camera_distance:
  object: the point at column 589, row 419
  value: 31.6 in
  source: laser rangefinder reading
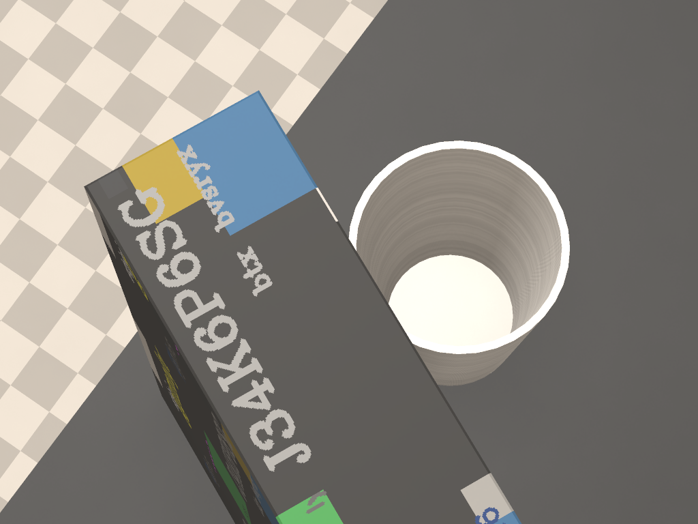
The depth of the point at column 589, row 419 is 31.6 in.
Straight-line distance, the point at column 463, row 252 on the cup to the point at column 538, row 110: 2.3 in.
